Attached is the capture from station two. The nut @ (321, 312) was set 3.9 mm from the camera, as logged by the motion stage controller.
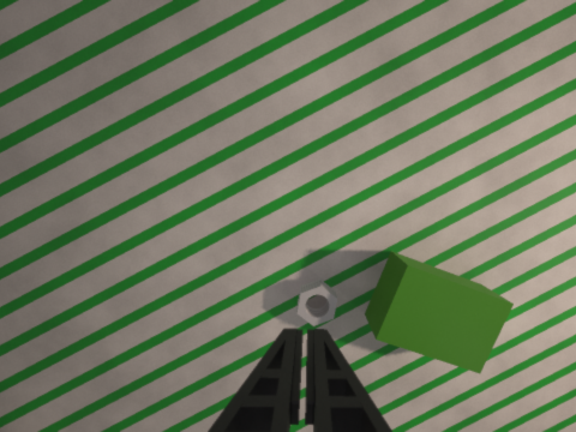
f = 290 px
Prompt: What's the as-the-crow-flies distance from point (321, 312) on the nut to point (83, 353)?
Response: Just about 172 mm.

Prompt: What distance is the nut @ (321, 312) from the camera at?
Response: Roughly 204 mm. The 3.9 mm figure must have the wrong number or unit.

